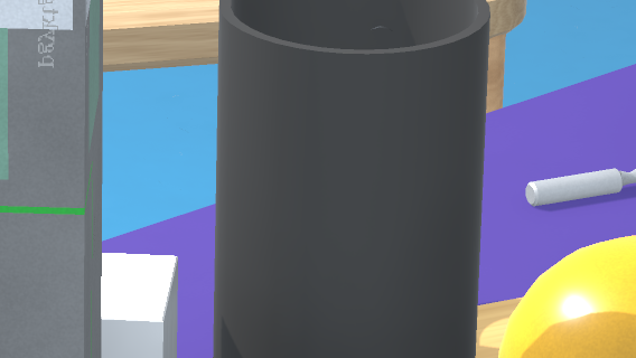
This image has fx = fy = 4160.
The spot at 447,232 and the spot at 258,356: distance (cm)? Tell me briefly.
Roughly 5.9 cm in a straight line.
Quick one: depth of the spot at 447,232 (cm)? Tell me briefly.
About 105.2 cm.
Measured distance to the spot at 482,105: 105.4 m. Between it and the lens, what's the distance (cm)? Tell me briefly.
About 105.4 cm, going by the photo. Is 105.4 m a typo?
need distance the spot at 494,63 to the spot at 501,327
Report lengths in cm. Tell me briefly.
Estimated: 94.2 cm.
